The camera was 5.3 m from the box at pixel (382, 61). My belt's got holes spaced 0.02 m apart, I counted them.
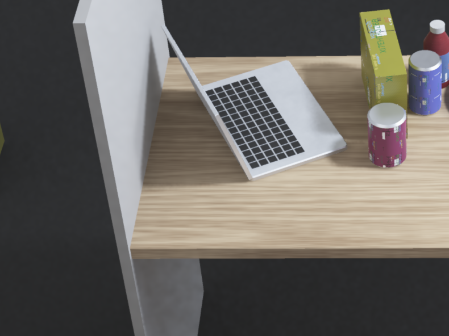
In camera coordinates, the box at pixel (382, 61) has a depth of 5.3 m.
